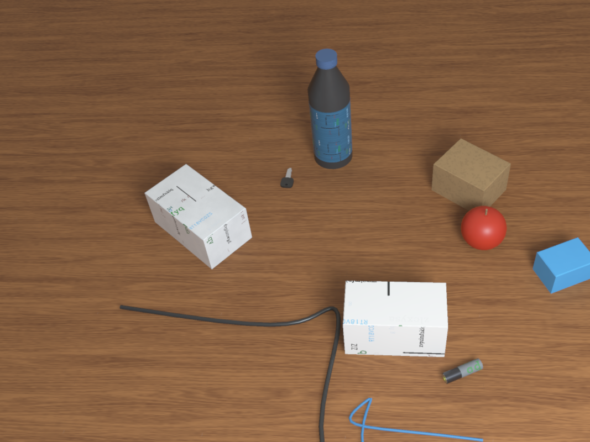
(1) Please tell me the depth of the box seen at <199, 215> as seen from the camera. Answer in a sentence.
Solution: The range from the camera to the box seen at <199, 215> is 103 cm.
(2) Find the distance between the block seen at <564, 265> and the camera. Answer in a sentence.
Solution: The block seen at <564, 265> has a depth from the camera of 95 cm.
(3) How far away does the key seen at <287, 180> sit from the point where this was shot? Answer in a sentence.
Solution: The key seen at <287, 180> has a depth from the camera of 115 cm.
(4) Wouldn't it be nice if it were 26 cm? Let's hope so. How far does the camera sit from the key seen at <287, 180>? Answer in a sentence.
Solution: The key seen at <287, 180> is at a depth of 115 cm.
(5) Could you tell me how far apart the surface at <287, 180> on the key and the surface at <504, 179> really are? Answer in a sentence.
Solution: Taking depth into account, the surface at <287, 180> on the key and the surface at <504, 179> are 32 cm apart.
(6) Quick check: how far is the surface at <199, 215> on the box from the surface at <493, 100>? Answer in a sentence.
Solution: As the crow flies, the surface at <199, 215> on the box to the surface at <493, 100> is 54 cm.
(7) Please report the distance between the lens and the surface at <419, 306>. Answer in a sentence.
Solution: Relative to the camera, the surface at <419, 306> sits at a depth of 90 cm.
